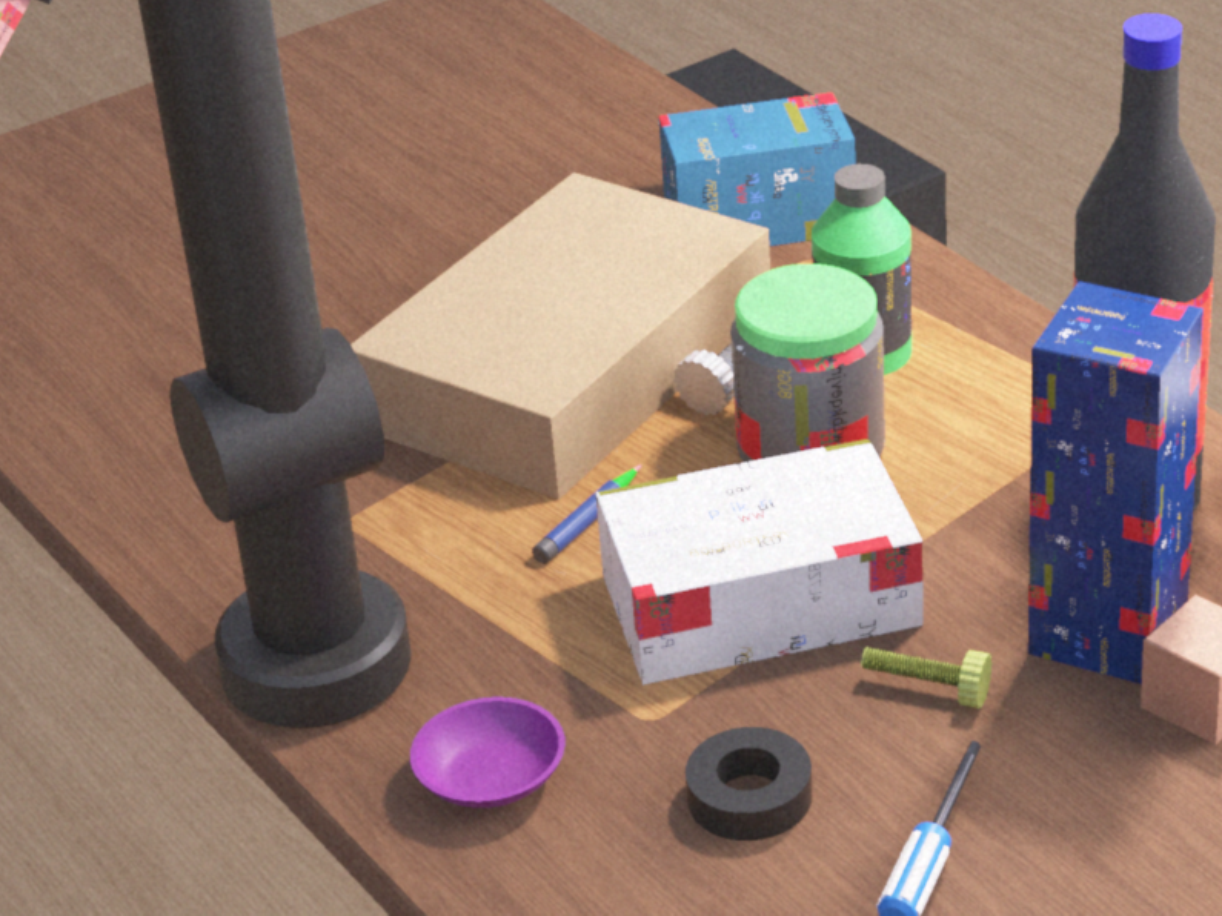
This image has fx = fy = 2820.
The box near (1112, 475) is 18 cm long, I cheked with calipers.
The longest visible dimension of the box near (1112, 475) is 18 cm.
